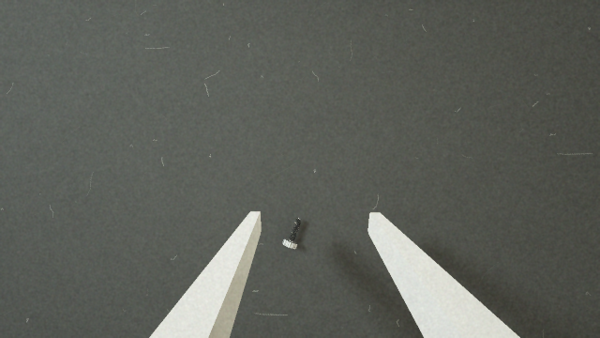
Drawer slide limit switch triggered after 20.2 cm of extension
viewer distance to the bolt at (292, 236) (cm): 17.6
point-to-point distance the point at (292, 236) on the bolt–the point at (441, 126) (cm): 15.4
